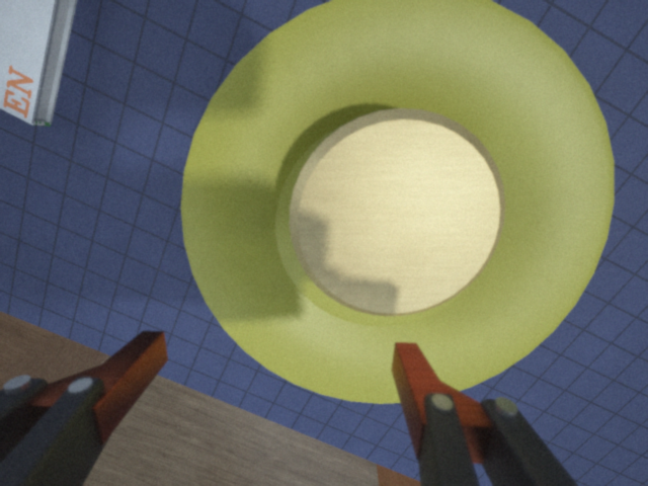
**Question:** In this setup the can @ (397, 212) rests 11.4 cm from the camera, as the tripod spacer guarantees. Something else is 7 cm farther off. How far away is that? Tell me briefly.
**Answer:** That would be 18.4 cm.

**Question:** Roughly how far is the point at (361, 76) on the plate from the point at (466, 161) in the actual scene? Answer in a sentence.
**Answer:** A straight line from the point at (361, 76) on the plate to the point at (466, 161) would be 5.7 cm long.

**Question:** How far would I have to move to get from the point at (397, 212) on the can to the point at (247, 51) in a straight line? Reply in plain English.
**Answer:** Straight-line distance, the point at (397, 212) on the can to the point at (247, 51): 9.9 cm.

